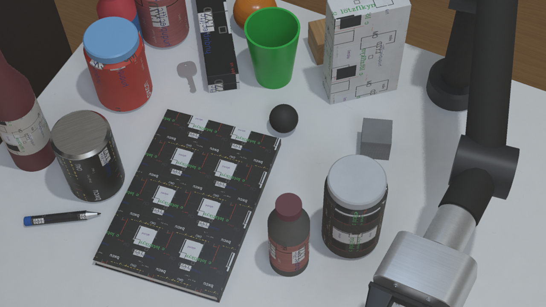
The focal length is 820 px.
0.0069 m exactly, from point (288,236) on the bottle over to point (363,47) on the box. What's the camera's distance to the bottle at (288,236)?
Roughly 0.919 m.

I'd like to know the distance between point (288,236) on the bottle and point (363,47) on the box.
About 0.287 m, going by the photo. Is 0.0069 m a typo?

